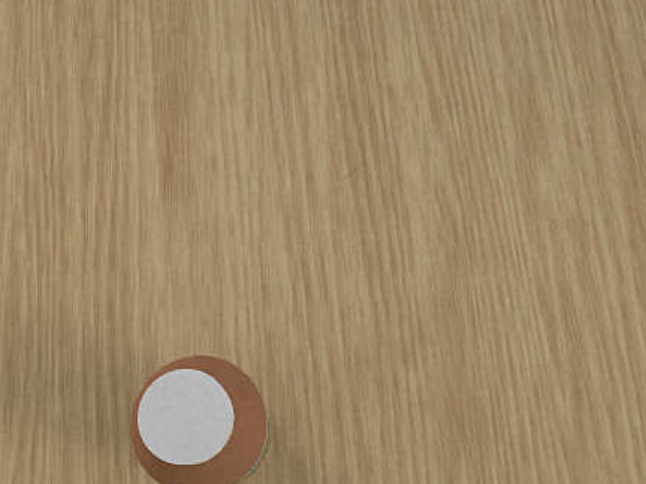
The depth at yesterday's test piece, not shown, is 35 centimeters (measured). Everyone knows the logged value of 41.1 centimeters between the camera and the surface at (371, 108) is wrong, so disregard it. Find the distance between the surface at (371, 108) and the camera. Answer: 42.4 centimeters
